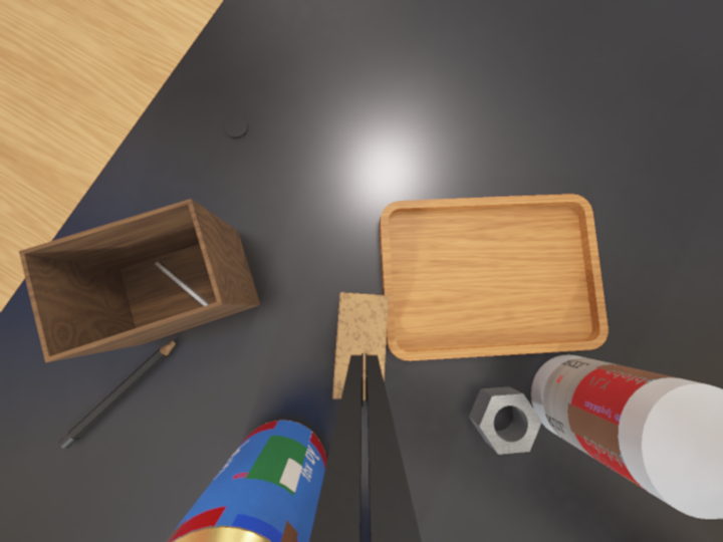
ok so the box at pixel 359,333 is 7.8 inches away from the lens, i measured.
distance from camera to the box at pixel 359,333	7.8 inches
